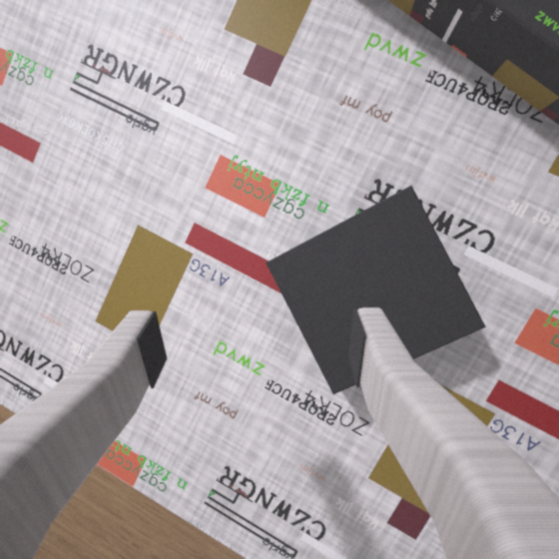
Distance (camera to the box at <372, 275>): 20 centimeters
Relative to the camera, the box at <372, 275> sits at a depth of 20 centimeters.
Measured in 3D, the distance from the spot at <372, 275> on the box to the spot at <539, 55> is 15 centimeters.
